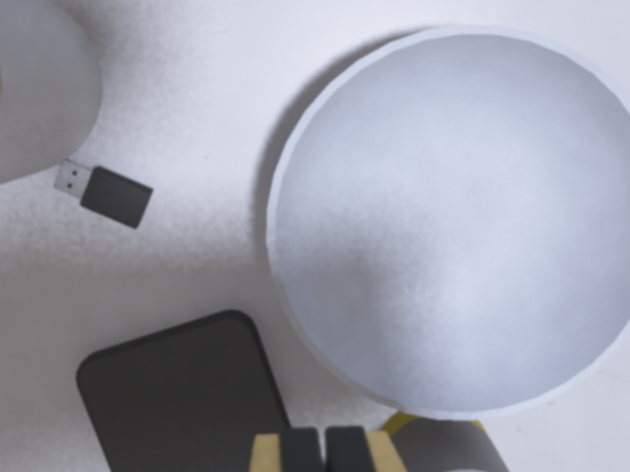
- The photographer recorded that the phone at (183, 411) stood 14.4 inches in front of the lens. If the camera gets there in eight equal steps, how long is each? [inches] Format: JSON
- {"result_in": 1.8}
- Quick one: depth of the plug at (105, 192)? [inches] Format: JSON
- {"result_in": 13.6}
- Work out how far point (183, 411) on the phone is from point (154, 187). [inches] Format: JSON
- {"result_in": 4.1}
